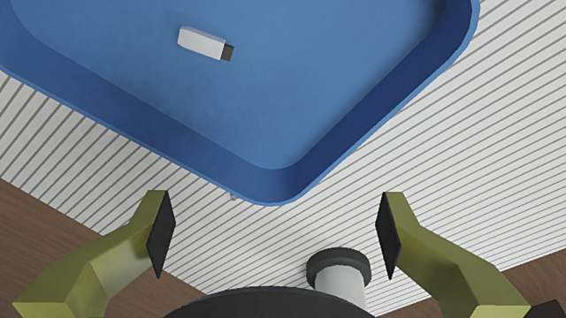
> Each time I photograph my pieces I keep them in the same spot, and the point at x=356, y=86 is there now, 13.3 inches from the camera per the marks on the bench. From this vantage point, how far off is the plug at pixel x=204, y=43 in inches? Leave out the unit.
12.1
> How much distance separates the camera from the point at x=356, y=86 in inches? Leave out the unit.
13.3
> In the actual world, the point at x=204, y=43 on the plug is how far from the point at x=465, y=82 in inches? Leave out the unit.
9.3
